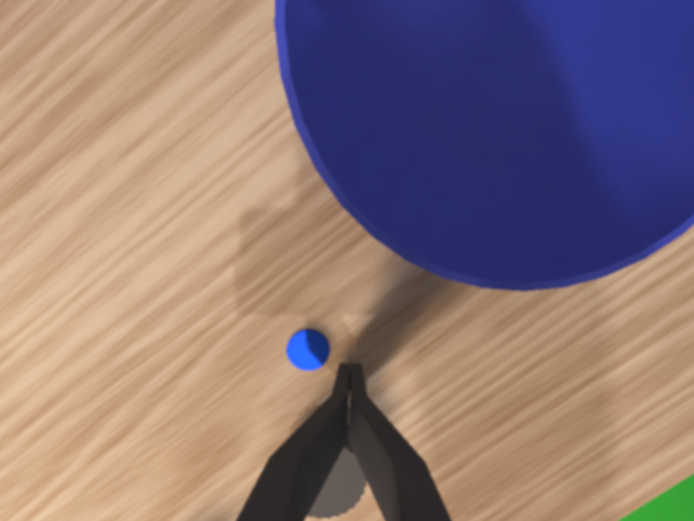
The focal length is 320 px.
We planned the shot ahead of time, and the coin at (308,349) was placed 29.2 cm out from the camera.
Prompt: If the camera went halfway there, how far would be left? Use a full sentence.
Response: That comes to 14.6 cm.

